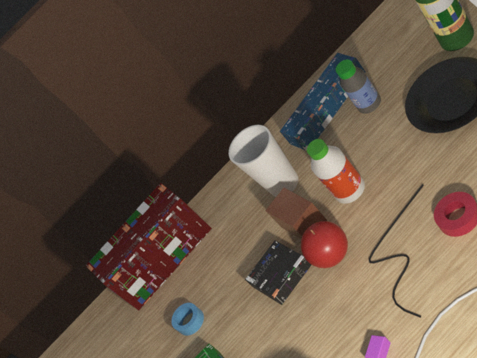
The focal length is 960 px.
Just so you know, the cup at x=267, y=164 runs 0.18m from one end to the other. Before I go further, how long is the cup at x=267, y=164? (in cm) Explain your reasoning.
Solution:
True size = 18.0 cm (your figure)
Answer: 18.0 cm
